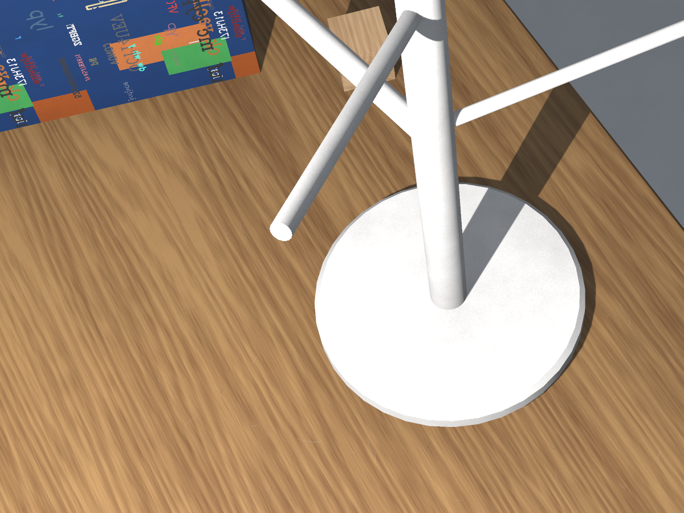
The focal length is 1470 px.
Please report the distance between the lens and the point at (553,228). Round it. 32 inches
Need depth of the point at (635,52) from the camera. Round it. 25 inches
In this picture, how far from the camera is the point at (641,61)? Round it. 76 inches
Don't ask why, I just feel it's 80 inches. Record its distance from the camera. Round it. 76 inches
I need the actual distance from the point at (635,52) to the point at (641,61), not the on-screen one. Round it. 52 inches
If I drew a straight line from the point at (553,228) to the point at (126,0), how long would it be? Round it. 11 inches
